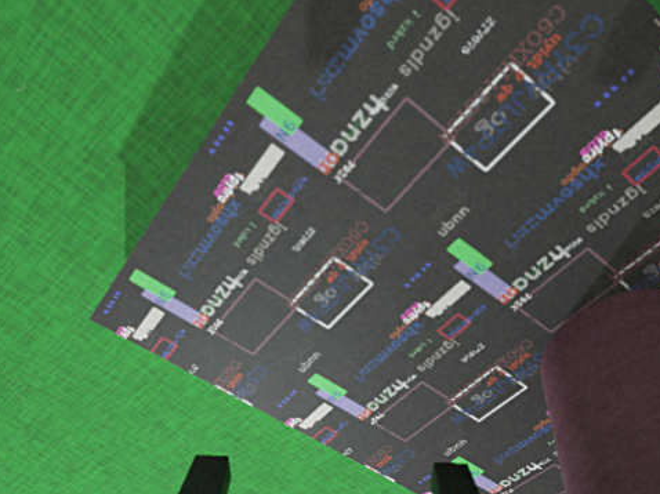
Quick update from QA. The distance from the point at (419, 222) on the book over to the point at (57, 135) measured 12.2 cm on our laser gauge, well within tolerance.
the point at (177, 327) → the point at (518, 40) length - 13.6 cm
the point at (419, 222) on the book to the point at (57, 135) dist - 12.2 cm
